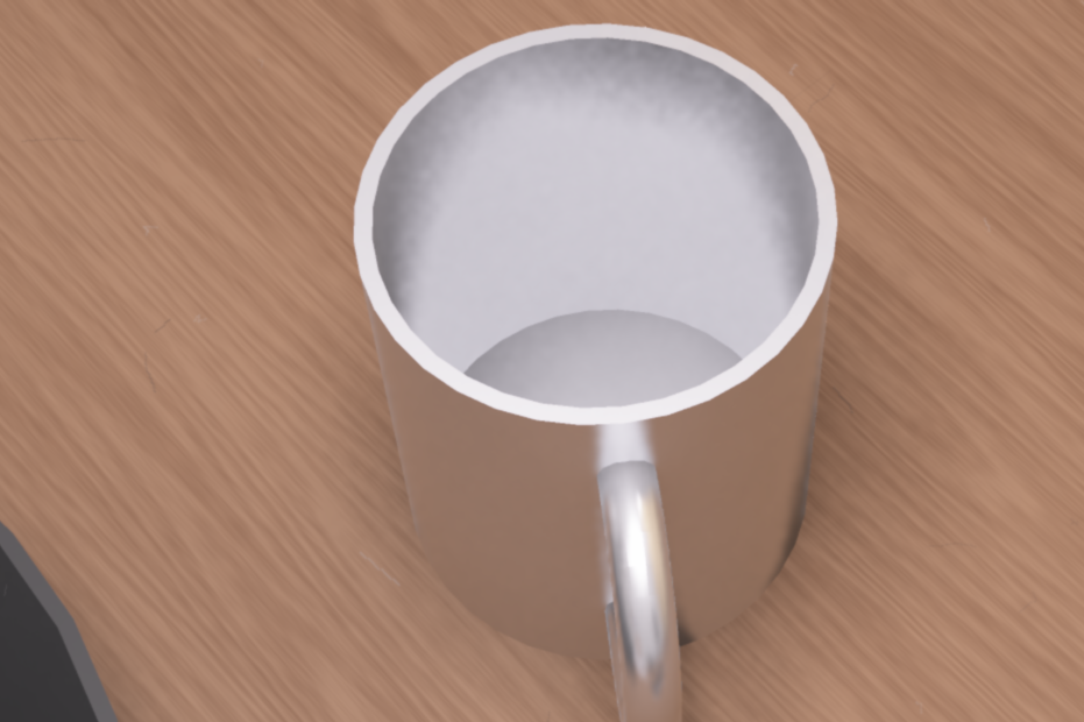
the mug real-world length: 0.119 m
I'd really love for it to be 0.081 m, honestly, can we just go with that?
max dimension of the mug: 0.119 m
